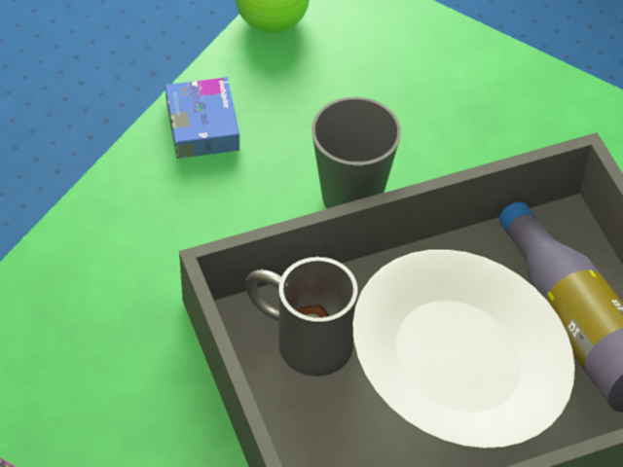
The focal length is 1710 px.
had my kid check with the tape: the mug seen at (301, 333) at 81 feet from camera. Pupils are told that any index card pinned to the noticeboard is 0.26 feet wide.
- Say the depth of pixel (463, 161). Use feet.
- 5.4 feet
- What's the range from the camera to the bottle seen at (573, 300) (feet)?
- 4.8 feet
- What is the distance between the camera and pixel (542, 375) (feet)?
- 4.7 feet
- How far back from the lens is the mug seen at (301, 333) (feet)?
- It looks closer to 4.7 feet, so I'd double-check that 81 feet.
